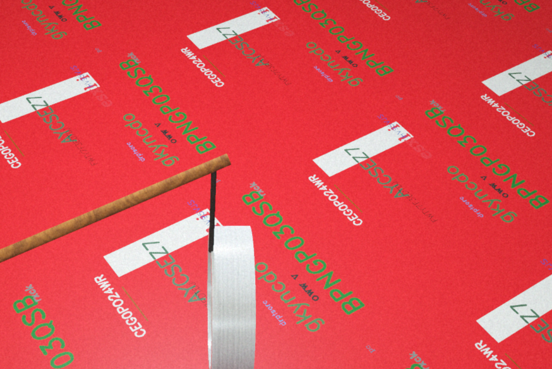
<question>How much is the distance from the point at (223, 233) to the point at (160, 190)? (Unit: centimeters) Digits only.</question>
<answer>7.7</answer>
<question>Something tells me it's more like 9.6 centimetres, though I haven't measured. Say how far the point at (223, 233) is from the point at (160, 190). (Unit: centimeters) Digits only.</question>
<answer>7.7</answer>
